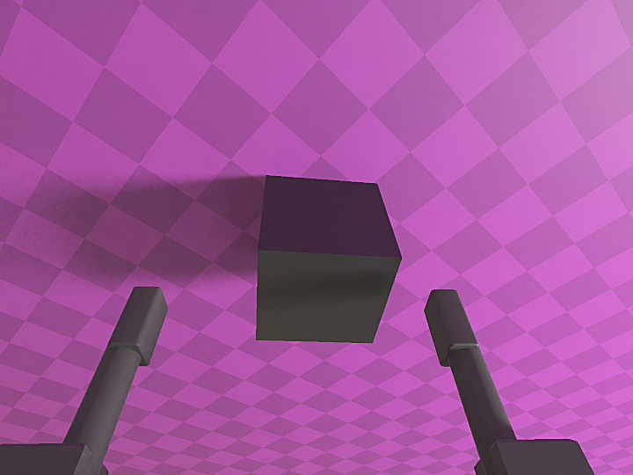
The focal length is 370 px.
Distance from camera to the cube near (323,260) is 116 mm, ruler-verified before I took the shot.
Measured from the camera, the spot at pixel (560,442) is 79 mm away.
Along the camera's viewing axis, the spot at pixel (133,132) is 133 mm out.
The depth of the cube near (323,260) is 116 mm.
